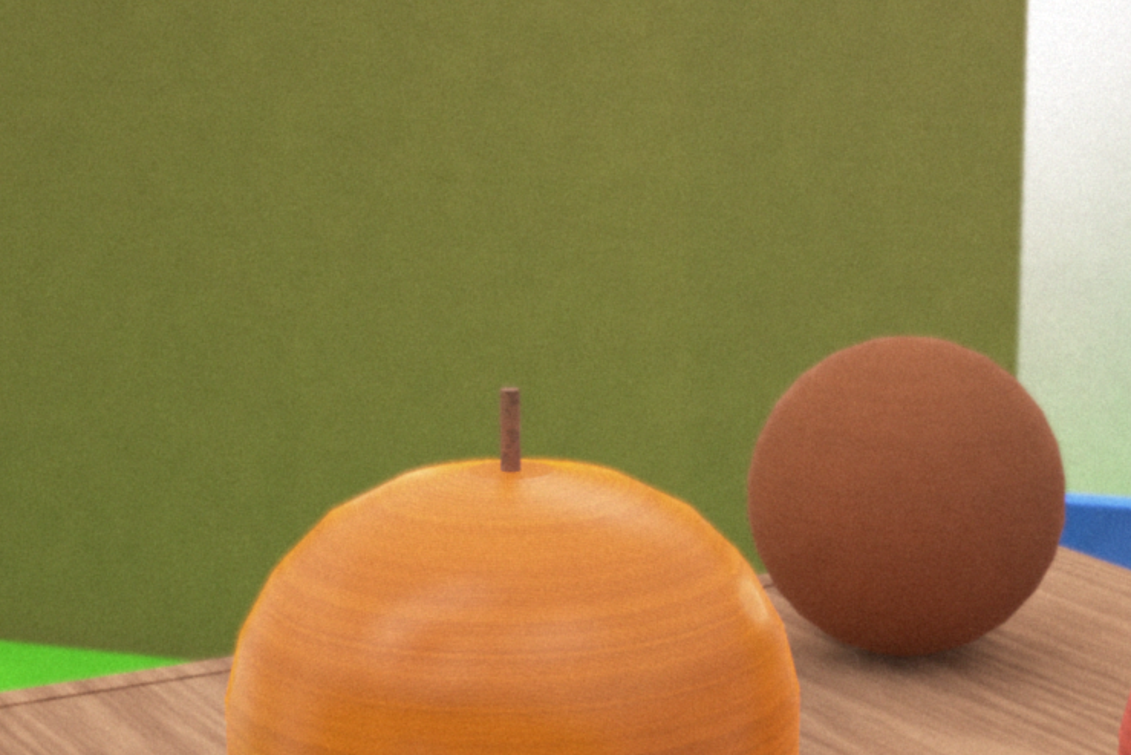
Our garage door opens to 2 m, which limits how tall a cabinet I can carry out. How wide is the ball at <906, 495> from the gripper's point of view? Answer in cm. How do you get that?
Depth ≈ 48.8 cm
Opposite edges: (747, 496), (1064, 496)
Size in the image = 1064 − 747 = 317 px
Focal length ≈ 2810 px
Actual size = depth × size in the image ÷ focal length = 48.8 × 317 ÷ 2810 = 5.5 cm
